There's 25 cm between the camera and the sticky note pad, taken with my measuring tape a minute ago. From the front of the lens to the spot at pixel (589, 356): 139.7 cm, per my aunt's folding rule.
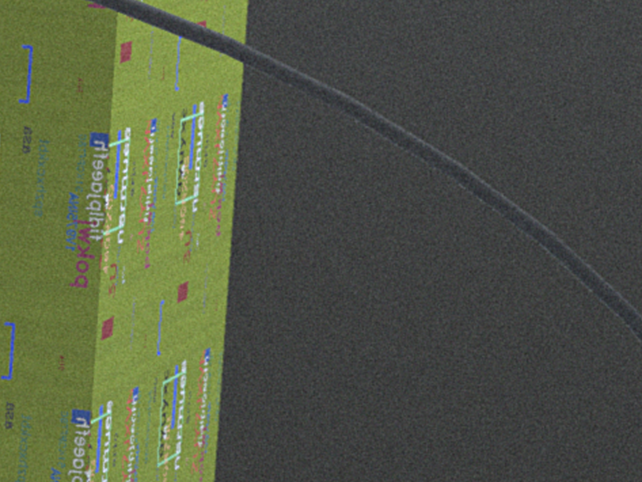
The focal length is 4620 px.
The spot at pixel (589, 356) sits 139.7 cm from the camera.
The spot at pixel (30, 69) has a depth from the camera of 82.1 cm.
